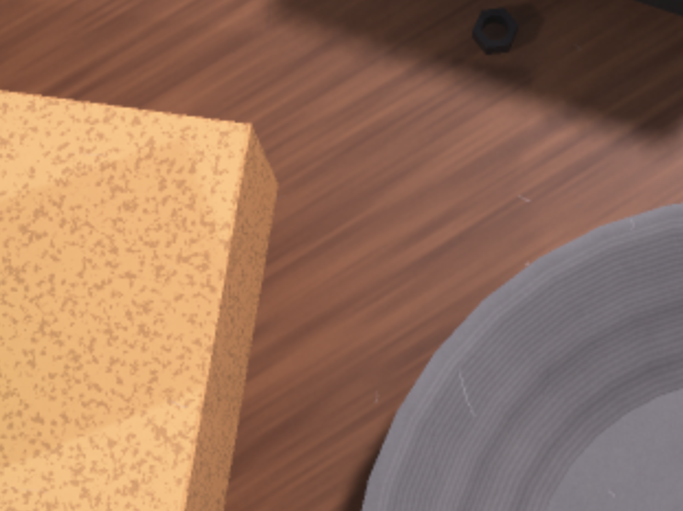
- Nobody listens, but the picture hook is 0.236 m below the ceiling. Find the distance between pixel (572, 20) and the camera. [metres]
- 0.338 m.
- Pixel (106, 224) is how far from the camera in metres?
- 0.286 m.
